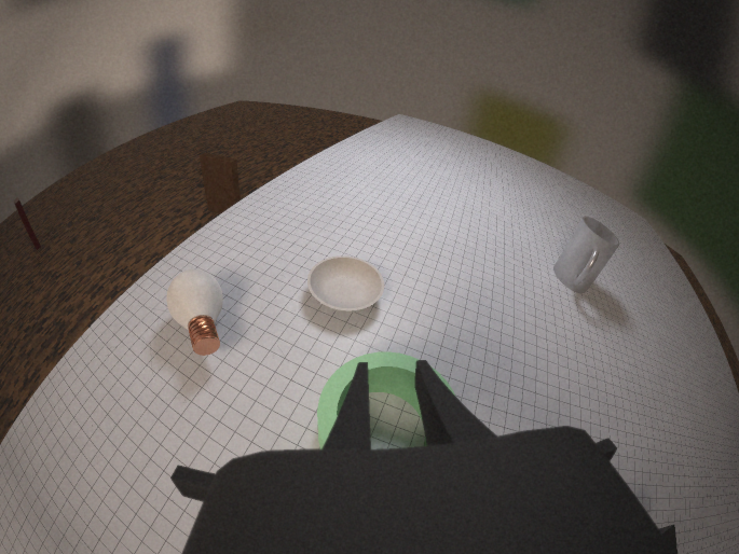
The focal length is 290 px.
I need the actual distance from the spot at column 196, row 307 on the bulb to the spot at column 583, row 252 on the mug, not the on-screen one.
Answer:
19.4 inches.
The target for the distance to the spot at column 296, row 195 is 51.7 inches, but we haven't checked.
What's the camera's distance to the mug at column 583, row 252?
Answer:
14.1 inches.
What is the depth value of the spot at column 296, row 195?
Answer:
18.4 inches.
